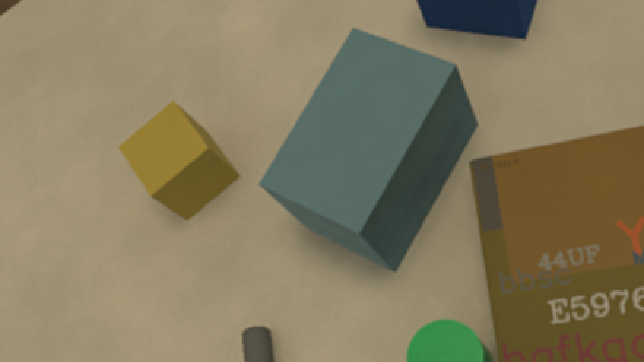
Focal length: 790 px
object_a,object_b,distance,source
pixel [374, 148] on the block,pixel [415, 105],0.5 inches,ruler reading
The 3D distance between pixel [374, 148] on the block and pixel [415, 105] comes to 0.5 inches.
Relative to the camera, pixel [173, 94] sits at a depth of 9.2 inches.
